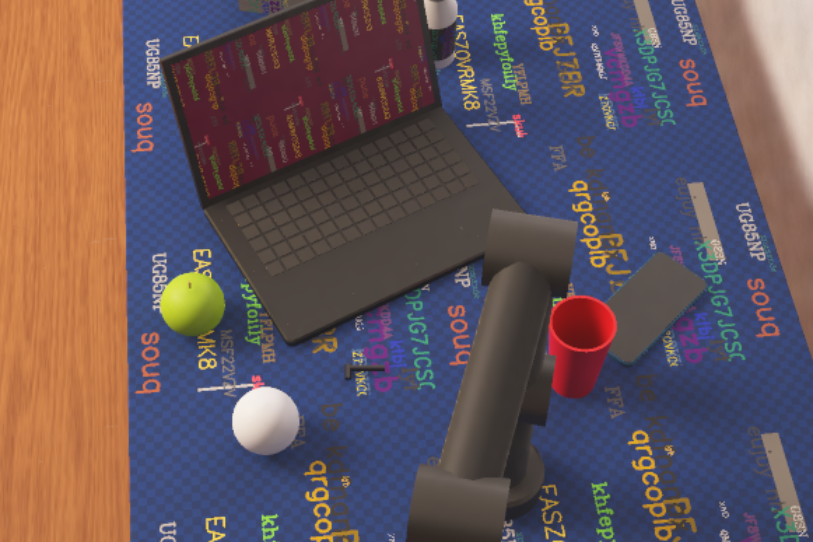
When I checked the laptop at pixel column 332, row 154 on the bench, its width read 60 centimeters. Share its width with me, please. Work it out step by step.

Physical span = 60.0 cm (as stated)
There's nothing to calculate: the width is 60.0 cm.
